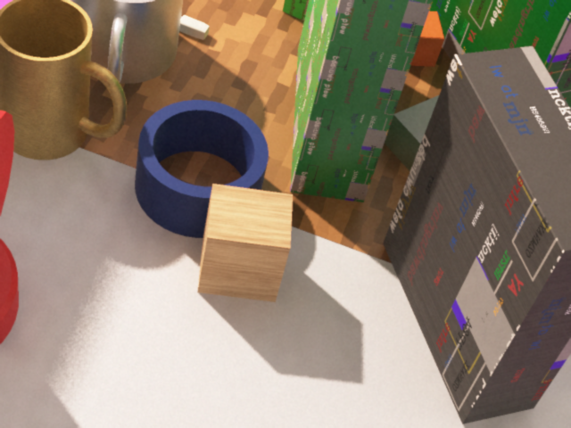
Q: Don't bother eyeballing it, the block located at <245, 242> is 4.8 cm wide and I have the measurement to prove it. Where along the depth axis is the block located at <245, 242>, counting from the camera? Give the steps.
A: True size = 4.8 cm (given)
Edges: (204, 238), (289, 248)
Size in the image = sqrt((289 - 204)**2 + (248 - 238)**2) = 86 px
Focal length ~ 1150 px
Depth = focal length * true size / size in the image = 1150 * 4.8 / 86 = 64.2 cm
